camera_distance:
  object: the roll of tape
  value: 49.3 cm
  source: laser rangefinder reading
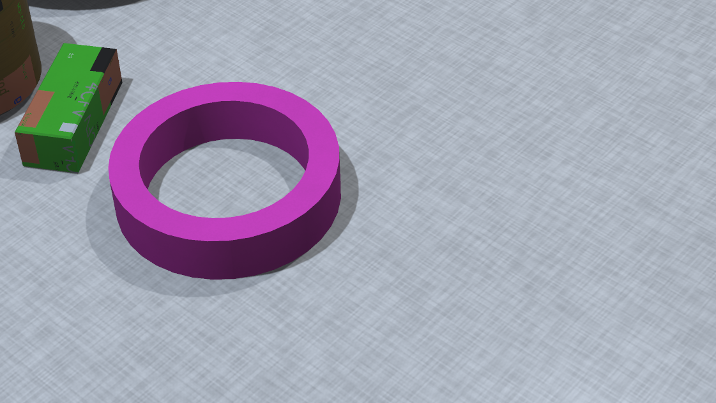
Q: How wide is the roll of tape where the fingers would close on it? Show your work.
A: Depth ≈ 49.3 cm (from the question)
Endpoints: (111, 190), (339, 171)
Apparent span = √((339 - 111)² + (190 - 171)²) = 229 px
Focal length ≈ 1460 px
Physical span = depth × apparent span / focal length = 49.3 × 229 / 1460 = 7.7 cm
